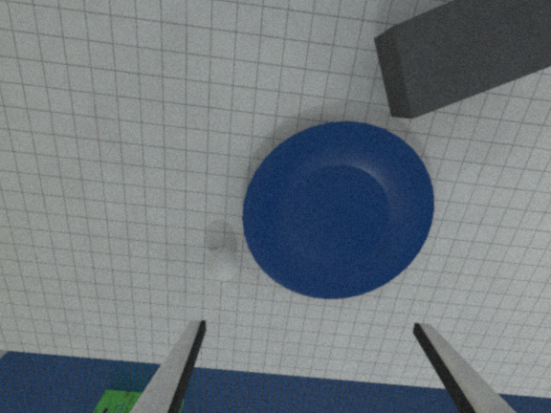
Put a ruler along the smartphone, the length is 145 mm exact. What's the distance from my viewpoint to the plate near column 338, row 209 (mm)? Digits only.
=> 347
